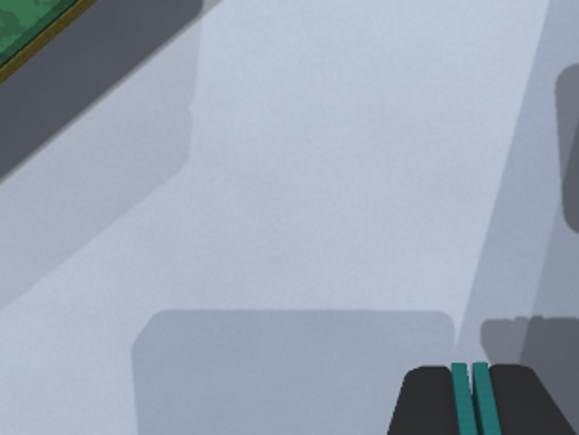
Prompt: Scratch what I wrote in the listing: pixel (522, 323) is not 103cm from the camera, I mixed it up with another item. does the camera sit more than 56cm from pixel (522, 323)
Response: no

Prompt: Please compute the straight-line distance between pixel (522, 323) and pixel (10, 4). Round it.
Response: approximately 10cm

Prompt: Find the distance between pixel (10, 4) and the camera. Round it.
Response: approximately 12cm

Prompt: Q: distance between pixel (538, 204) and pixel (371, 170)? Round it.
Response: approximately 3cm

